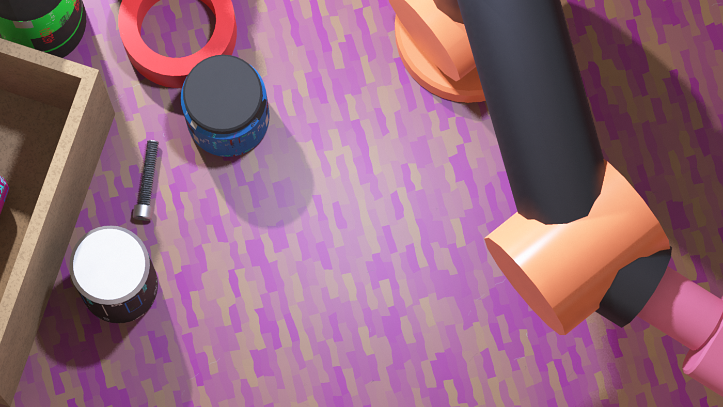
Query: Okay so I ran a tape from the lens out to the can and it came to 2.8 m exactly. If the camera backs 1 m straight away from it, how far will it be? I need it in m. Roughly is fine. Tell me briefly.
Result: That comes to 3.8 m.
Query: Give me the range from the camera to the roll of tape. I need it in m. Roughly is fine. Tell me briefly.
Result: 2.9 m from the camera.
